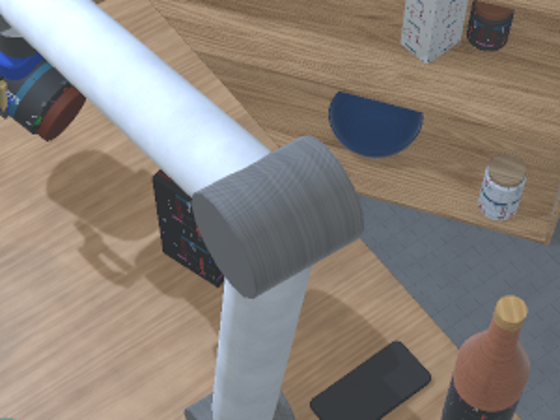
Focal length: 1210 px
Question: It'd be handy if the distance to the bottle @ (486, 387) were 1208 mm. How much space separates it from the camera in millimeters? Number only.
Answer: 1219

